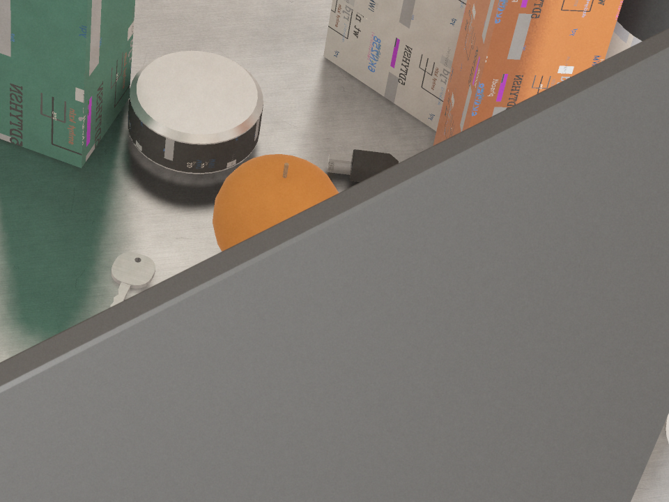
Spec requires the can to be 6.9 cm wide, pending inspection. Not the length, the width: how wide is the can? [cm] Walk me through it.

Distance: about 116.1 cm
Edges: (129, 107), (261, 116)
Span in pixels = sqrt((261 - 129)^2 + (116 - 107)^2) = 132 px
Focal length: about 1850 px
Actual span = distance * span in pixels / focal length = 116.1 * 132 / 1850 = 8.3 cm
